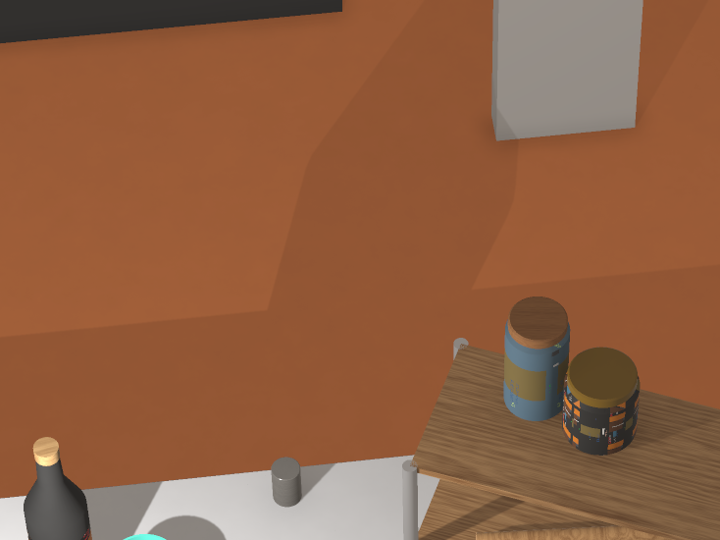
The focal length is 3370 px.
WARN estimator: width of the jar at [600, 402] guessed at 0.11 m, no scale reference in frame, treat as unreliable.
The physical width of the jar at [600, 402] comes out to 0.08 m.
